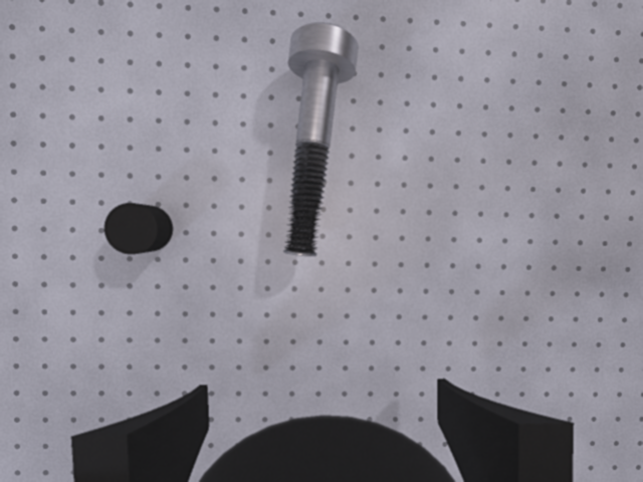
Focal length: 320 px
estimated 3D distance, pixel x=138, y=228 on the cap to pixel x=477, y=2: 14.7 centimetres.
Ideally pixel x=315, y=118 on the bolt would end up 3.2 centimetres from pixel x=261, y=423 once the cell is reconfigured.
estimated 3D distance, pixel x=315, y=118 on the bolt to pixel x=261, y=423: 11.3 centimetres.
